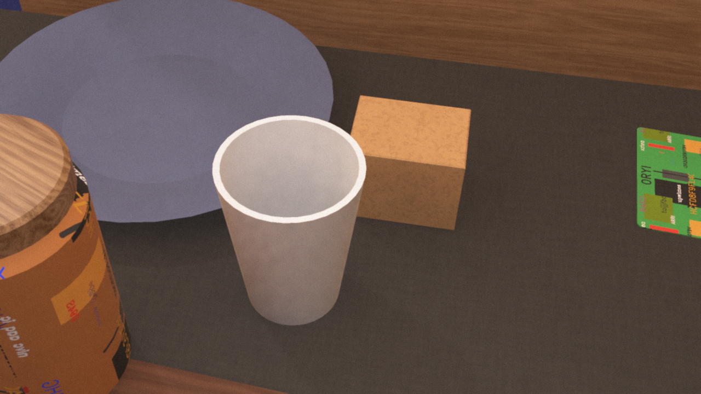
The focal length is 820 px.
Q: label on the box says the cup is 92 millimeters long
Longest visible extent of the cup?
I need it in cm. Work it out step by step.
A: Real span = 9.2 cm (given)
So the length is 9.2 cm.
